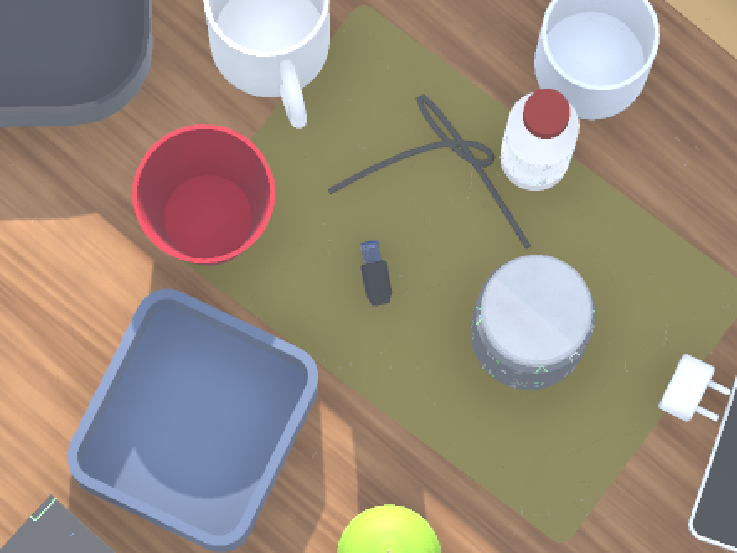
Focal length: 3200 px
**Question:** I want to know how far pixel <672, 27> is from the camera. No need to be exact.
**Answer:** The camera is 2.2 meters from pixel <672, 27>.

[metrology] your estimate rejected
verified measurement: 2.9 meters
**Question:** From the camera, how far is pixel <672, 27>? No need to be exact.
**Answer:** I'll go with the given 2.9 meters.

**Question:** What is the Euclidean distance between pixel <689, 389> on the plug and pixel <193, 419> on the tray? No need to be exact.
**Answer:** It comes to 0.4 meters.

